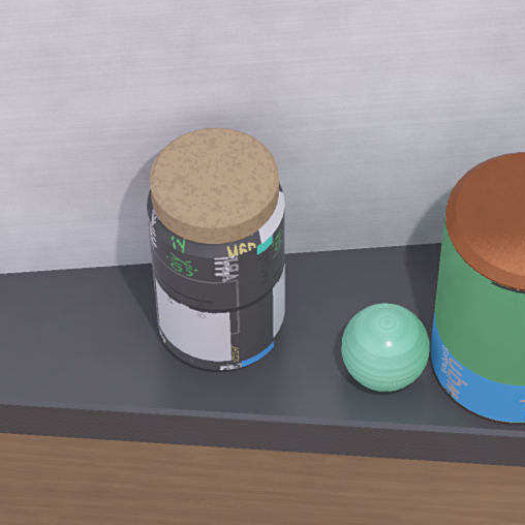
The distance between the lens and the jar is 788 mm.
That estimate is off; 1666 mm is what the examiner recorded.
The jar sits 1666 mm from the camera.
